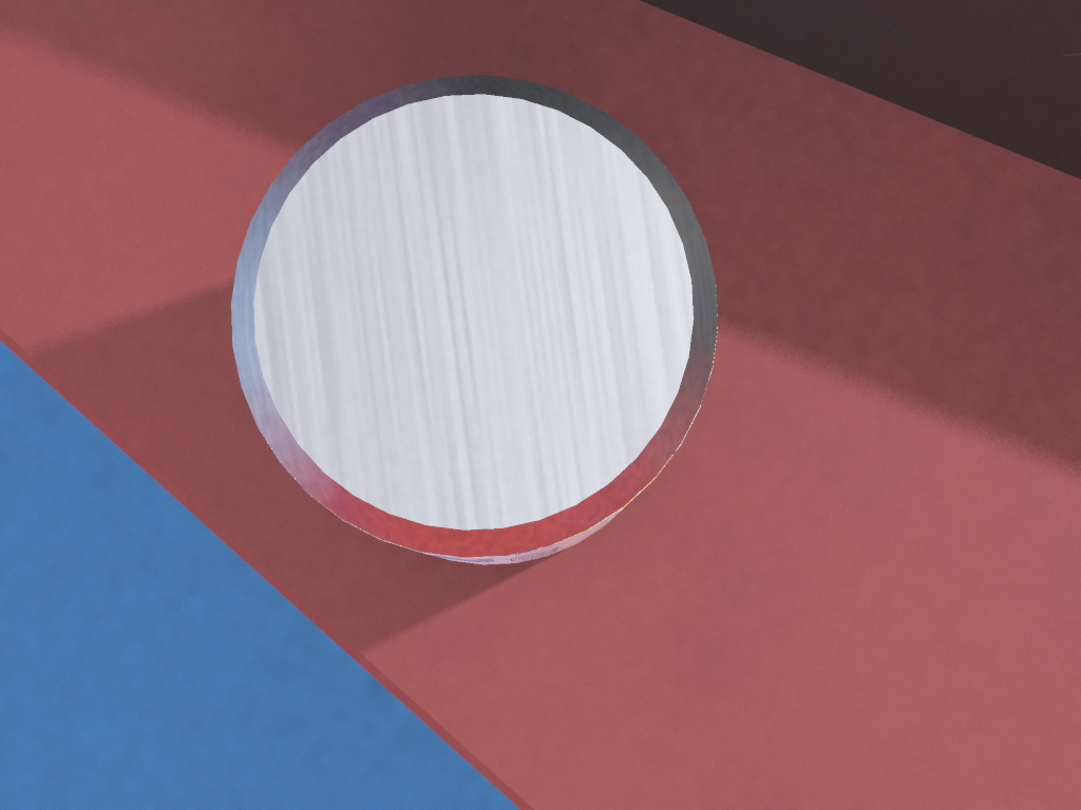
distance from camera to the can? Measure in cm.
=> approximately 30.3 centimetres
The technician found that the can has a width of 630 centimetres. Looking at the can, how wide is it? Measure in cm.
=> 630 centimetres can't be right. It looks like about 7.4 centimetres.
